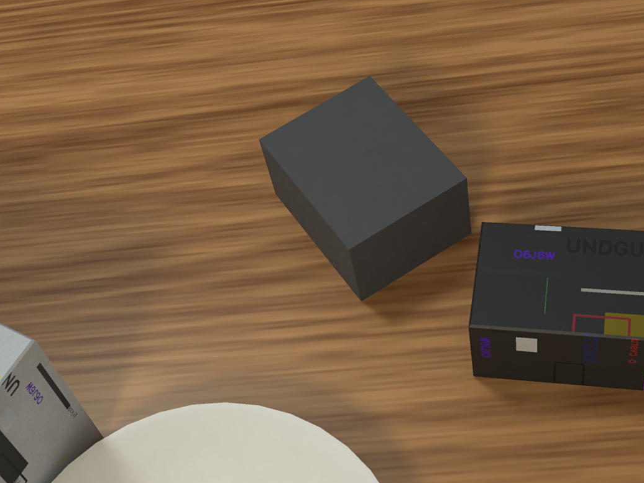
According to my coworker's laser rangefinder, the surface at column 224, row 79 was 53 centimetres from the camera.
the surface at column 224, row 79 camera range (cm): 53
